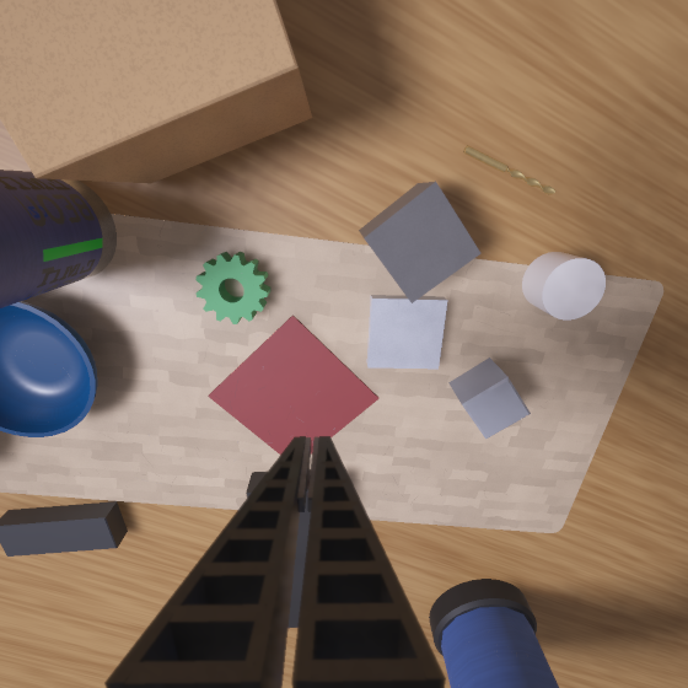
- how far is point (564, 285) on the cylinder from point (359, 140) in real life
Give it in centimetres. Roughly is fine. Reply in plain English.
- As the crow flies, point (564, 285) on the cylinder to point (359, 140) is 14 cm.
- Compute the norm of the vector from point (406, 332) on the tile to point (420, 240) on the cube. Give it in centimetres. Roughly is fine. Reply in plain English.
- Going straight from point (406, 332) on the tile to point (420, 240) on the cube covers 7 cm.
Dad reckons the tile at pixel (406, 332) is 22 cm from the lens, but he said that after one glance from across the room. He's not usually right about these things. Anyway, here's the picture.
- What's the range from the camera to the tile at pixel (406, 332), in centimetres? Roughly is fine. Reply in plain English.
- The tile at pixel (406, 332) is at a depth of 24 cm.
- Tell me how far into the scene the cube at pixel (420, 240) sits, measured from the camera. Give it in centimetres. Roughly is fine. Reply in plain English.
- The range from the camera to the cube at pixel (420, 240) is 19 cm.
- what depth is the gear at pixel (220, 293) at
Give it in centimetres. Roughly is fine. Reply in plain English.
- The depth of the gear at pixel (220, 293) is 23 cm.
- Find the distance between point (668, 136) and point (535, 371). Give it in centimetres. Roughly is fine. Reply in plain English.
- The Euclidean distance from point (668, 136) to point (535, 371) measures 15 cm.
